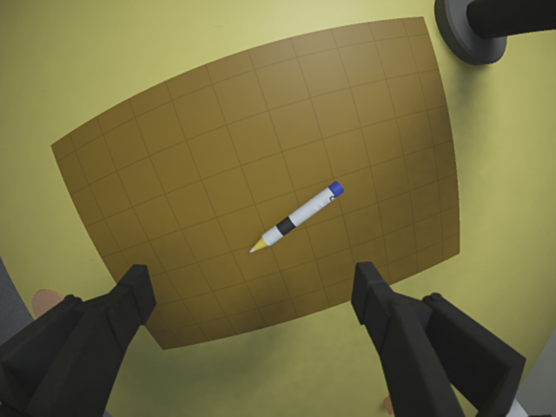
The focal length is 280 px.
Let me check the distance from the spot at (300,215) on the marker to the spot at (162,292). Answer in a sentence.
From the spot at (300,215) on the marker to the spot at (162,292) it is 15.9 cm.

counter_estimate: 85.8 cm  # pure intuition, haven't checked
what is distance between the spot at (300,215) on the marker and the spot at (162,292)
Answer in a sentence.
In the real scene, the spot at (300,215) on the marker and the spot at (162,292) are separated by 15.9 cm, point to point.

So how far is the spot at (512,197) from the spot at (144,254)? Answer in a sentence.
The straight-line distance between the spot at (512,197) and the spot at (144,254) is 42.7 cm.

